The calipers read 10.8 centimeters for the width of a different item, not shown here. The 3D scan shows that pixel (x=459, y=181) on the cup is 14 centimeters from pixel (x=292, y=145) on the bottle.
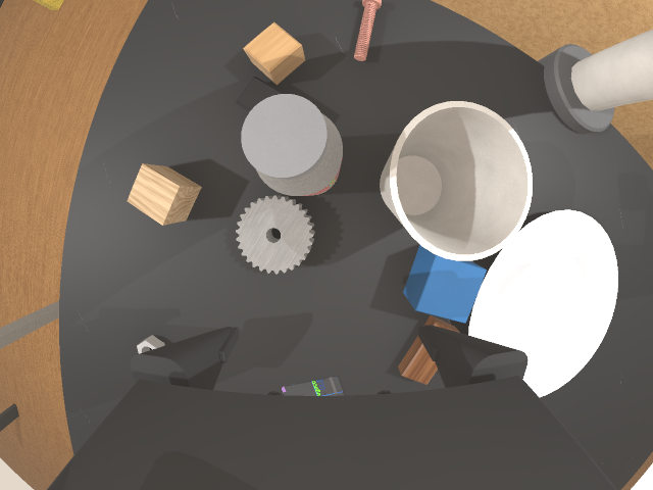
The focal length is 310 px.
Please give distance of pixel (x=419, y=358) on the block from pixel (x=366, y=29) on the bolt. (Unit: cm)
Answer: 26.6 centimeters
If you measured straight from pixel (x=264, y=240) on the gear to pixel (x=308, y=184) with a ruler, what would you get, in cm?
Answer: 9.8 centimeters
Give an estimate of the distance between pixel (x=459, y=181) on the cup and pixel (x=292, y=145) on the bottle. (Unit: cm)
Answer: 14 centimeters
